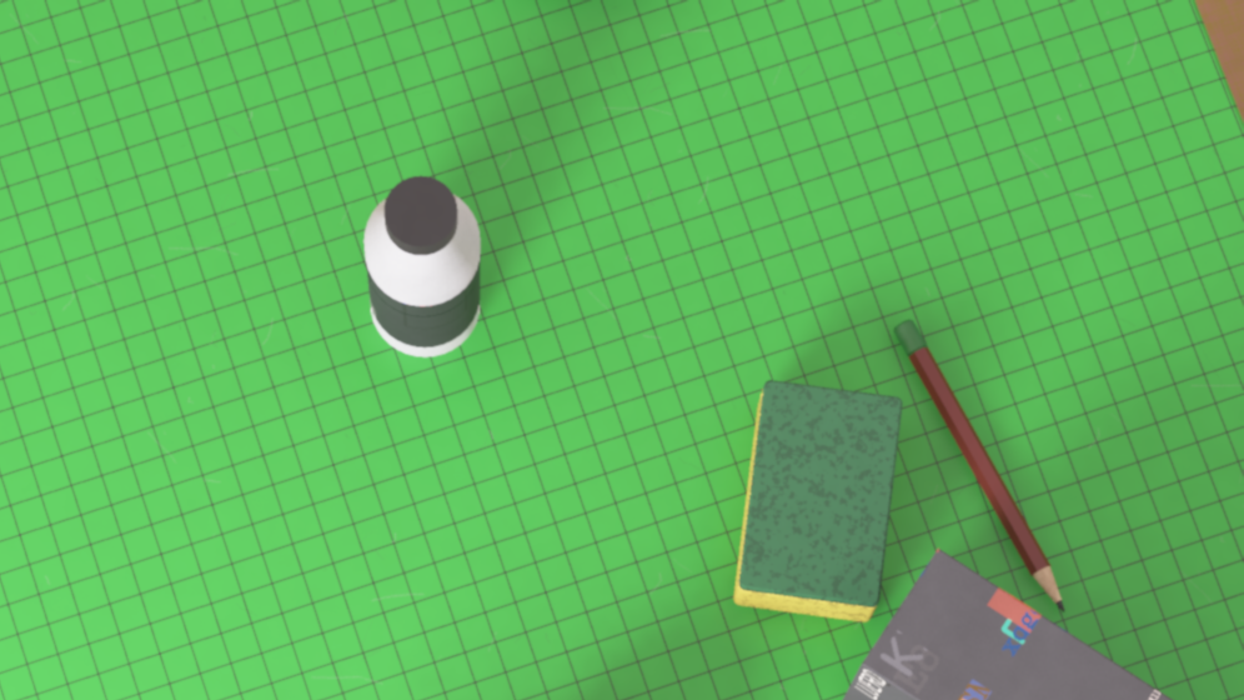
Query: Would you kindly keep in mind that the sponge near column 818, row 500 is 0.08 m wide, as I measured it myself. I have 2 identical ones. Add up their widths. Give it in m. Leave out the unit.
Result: 0.16
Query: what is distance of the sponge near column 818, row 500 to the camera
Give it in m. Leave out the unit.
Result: 2.13
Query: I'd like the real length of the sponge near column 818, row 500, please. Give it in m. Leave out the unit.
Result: 0.13
